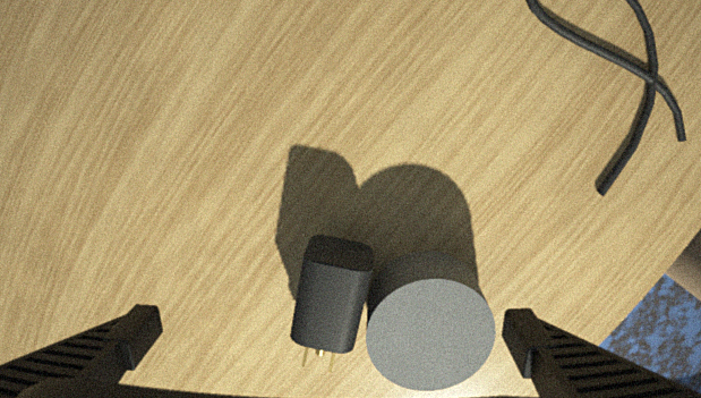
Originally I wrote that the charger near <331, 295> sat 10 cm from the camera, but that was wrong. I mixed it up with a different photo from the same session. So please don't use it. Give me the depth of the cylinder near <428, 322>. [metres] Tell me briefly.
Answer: About 0.19 meters.
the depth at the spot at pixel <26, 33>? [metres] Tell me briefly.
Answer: Somewhere near 0.202 meters.
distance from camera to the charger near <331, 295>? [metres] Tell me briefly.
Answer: Maybe 0.188 meters.
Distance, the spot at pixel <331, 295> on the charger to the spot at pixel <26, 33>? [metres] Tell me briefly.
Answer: I'd say 0.213 meters.
